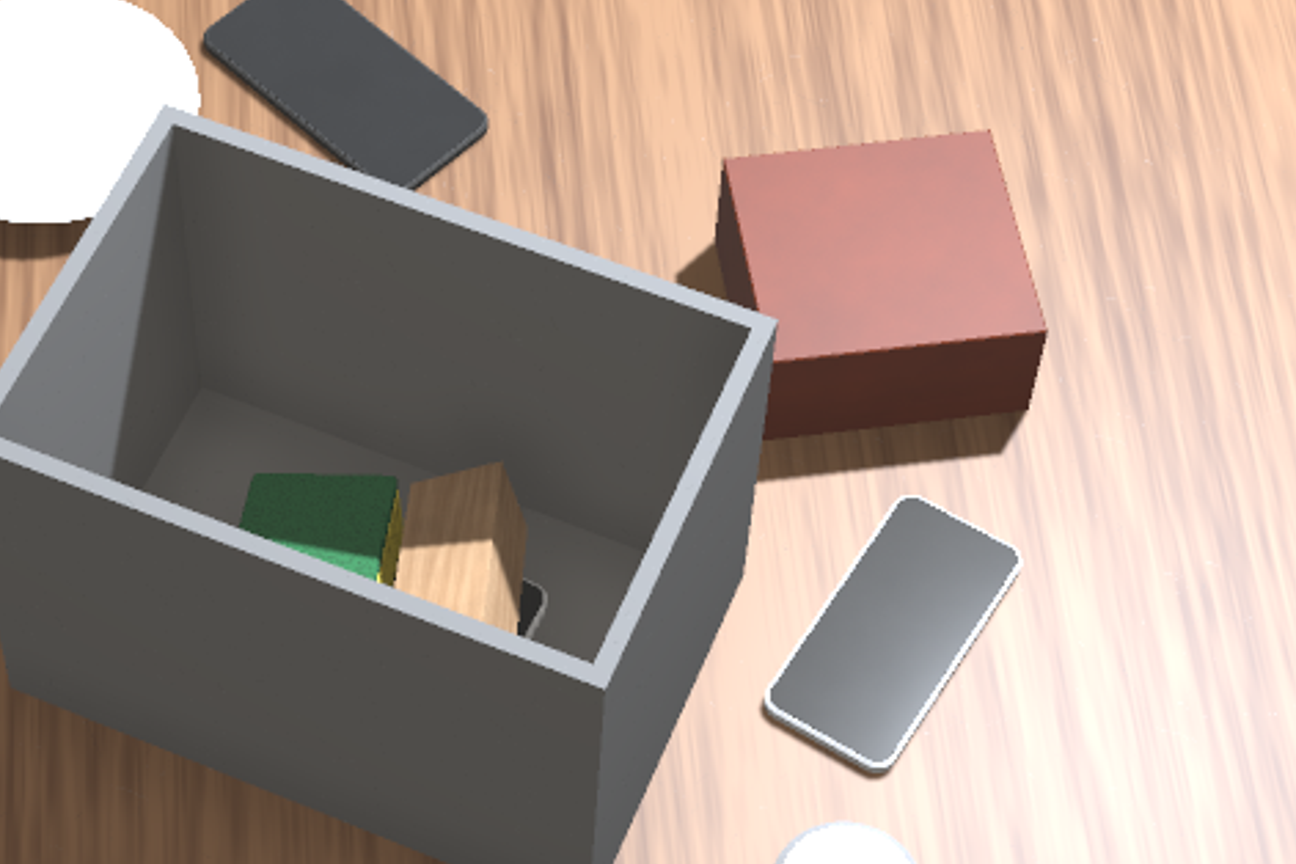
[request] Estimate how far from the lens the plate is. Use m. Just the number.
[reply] 1.85
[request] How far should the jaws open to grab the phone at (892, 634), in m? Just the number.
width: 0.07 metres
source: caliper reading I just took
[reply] 0.07
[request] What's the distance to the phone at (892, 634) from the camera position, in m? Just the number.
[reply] 1.68
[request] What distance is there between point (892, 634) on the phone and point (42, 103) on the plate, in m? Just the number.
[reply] 0.55
